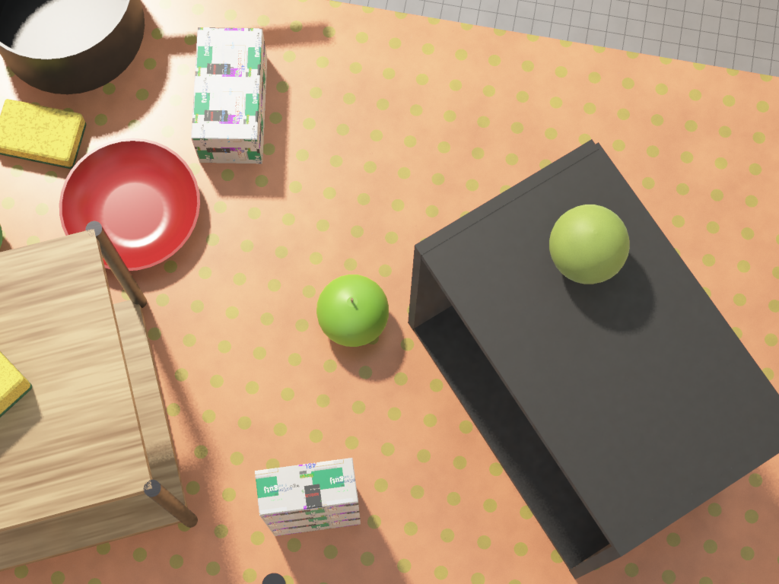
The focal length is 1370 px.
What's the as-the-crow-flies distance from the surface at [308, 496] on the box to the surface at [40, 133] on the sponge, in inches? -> I'd say 20.9 inches.
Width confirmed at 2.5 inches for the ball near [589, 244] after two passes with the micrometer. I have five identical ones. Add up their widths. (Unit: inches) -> That comes to 12.5 inches.
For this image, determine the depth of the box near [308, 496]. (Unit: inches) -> Depth: 46.6 inches.
